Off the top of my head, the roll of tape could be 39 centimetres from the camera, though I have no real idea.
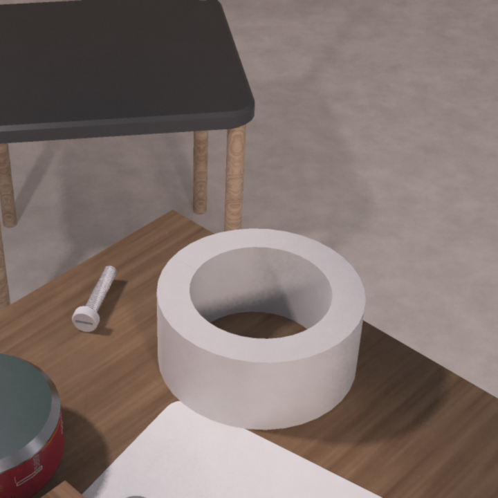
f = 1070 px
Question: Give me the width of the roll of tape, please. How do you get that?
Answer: Depth ≈ 56.0 cm
Opposite edges: (158, 328), (361, 328)
Apparent size = 361 - 158 = 203 px
Real size = depth × apparent size / focal length = 56.0 × 203 / 1070 = 10.6 cm
